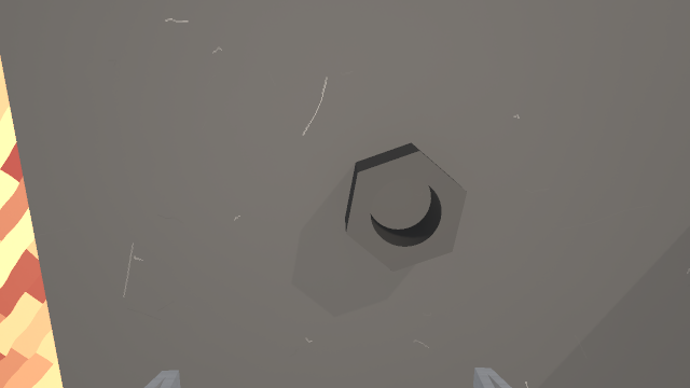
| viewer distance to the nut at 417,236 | 18.8 centimetres |
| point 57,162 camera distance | 19.3 centimetres |
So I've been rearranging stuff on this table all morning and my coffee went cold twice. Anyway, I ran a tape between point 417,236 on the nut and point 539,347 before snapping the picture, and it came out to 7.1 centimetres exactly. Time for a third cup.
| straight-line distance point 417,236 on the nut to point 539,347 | 7.1 centimetres |
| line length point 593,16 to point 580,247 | 8 centimetres |
